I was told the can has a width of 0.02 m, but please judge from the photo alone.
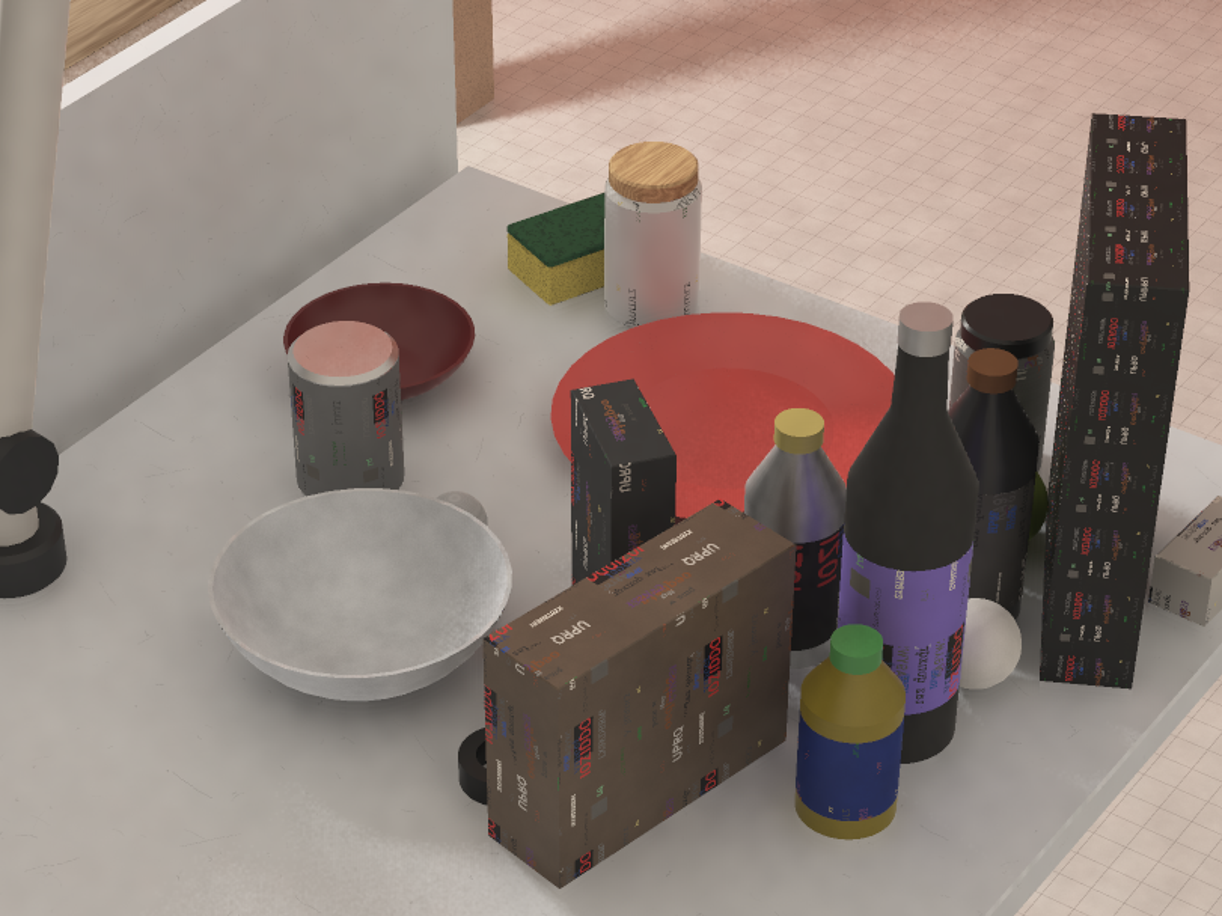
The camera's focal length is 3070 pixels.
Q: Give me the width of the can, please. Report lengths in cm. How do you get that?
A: Distance from the camera ≈ 204.0 cm
Edge pixels: (291, 410), (399, 402)
Apparent span = sqrt((399 - 291)^2 + (410 - 402)^2) = 108 px
Actual span = distance from the camera * apparent span / focal length = 204.0 * 108 / 3070 = 7.2 cm
